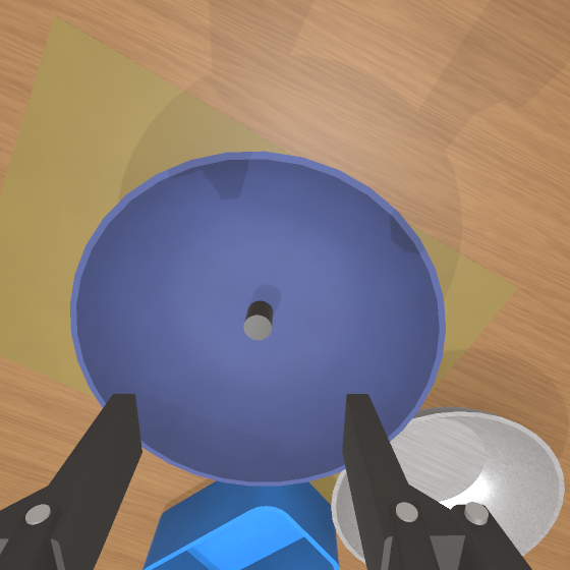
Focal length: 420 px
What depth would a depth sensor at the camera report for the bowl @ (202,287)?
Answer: About 25 centimeters.
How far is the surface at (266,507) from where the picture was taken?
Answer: About 26 centimeters.
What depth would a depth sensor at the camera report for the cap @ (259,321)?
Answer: About 23.5 centimeters.
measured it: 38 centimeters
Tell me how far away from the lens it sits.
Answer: 38 centimeters.
